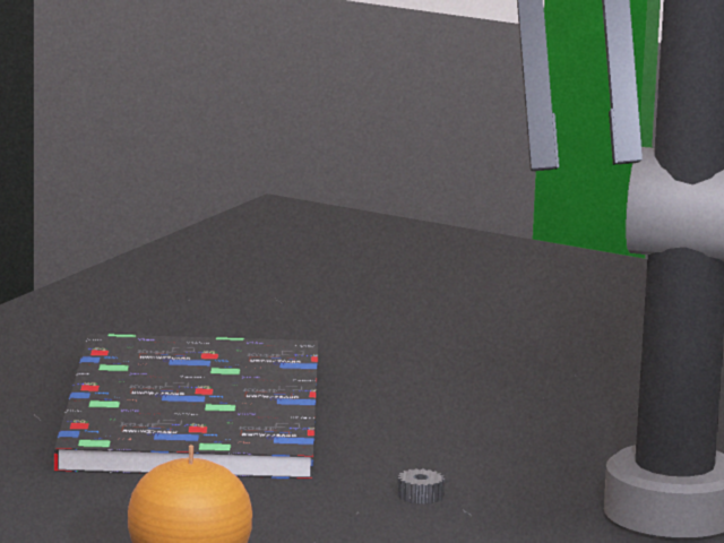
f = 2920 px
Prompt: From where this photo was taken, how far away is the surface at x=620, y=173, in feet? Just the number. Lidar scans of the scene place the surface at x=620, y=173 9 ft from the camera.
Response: 9

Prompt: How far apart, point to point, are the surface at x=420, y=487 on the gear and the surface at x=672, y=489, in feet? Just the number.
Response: 0.5

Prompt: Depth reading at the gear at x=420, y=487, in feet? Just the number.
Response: 5.3

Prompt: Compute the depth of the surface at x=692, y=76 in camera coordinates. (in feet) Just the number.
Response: 5

